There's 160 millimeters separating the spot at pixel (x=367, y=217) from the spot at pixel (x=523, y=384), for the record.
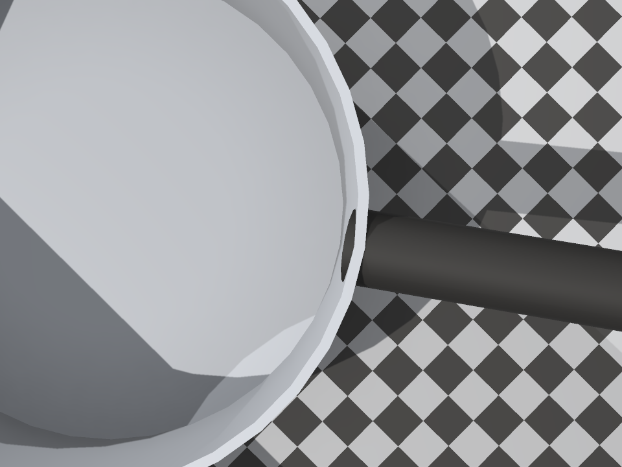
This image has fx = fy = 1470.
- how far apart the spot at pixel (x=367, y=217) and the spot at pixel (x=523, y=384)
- 160 millimeters
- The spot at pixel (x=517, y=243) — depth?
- 537 millimeters
